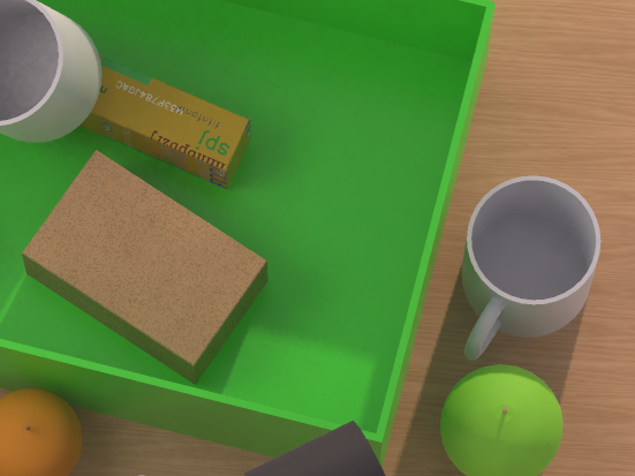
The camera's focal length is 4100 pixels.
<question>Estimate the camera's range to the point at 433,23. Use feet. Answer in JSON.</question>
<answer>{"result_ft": 8.9}</answer>
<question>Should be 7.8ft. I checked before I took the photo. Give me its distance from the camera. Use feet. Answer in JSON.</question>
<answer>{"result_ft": 7.8}</answer>
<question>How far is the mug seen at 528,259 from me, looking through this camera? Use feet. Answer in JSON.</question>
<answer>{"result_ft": 7.8}</answer>
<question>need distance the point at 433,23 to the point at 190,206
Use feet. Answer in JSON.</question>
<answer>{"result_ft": 0.6}</answer>
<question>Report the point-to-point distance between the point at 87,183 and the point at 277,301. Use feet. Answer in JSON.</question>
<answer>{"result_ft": 0.4}</answer>
